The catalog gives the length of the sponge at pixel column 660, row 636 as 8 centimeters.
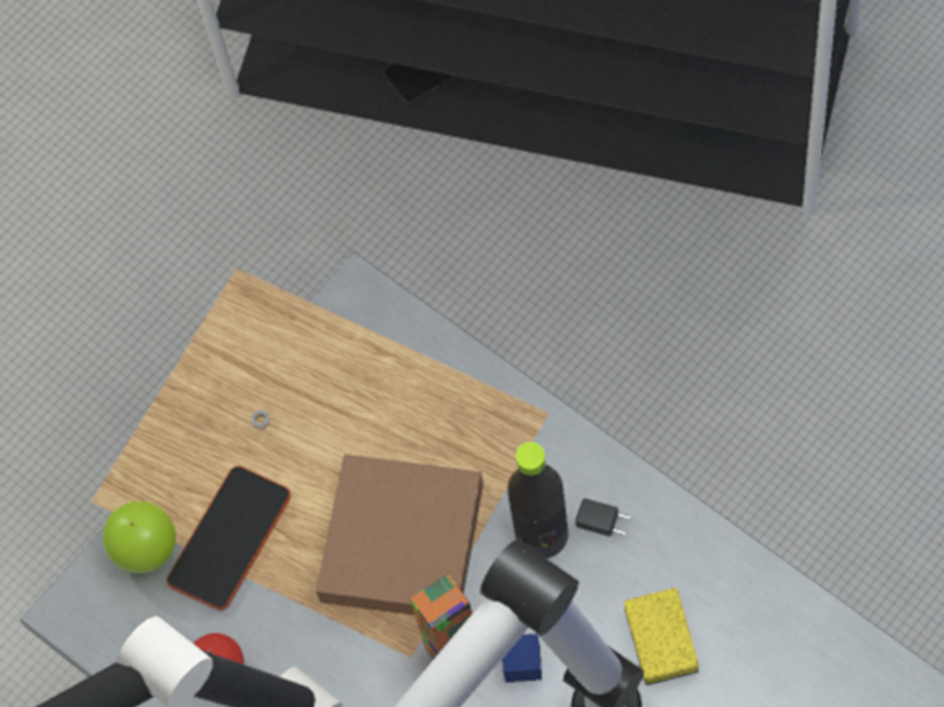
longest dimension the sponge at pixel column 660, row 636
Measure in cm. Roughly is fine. 8 centimeters
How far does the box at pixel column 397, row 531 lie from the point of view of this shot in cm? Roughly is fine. 237 centimeters
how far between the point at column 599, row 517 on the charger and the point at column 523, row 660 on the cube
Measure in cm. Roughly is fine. 16 centimeters
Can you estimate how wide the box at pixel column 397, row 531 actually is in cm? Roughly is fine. 13 centimeters
